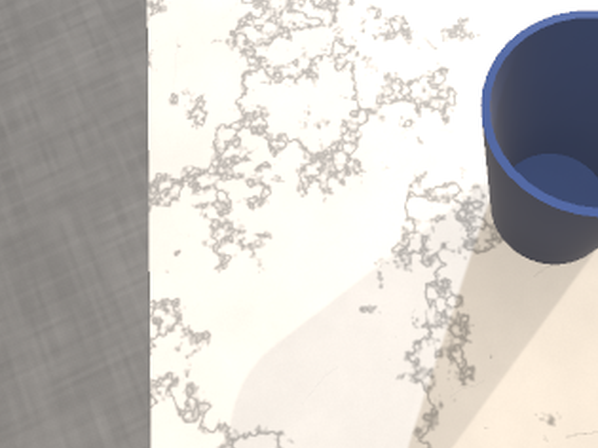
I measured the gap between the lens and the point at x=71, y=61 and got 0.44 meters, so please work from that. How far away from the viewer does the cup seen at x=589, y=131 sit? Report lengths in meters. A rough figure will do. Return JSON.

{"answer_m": 0.36}

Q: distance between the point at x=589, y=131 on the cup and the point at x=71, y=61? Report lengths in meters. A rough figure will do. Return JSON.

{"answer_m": 0.25}

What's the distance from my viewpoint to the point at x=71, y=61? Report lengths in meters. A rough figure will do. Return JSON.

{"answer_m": 0.44}

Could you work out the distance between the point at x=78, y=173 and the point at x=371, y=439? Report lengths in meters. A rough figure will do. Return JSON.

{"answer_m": 0.18}

